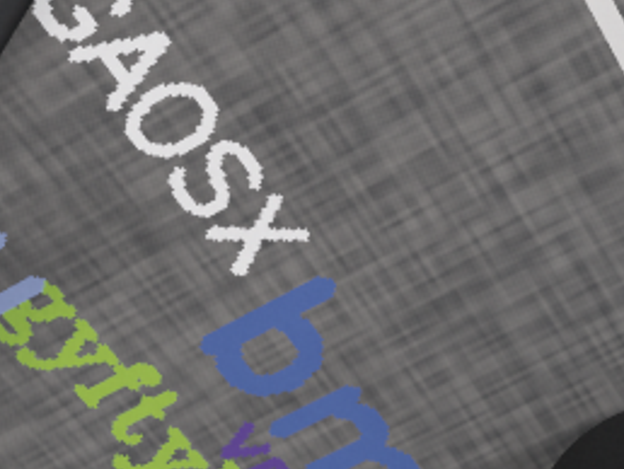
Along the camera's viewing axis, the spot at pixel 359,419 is 10.2 inches out.
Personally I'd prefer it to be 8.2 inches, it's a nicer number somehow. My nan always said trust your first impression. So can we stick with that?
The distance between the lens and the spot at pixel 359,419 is 10.2 inches.
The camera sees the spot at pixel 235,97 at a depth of 8.9 inches.
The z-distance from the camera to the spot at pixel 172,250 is 9.5 inches.
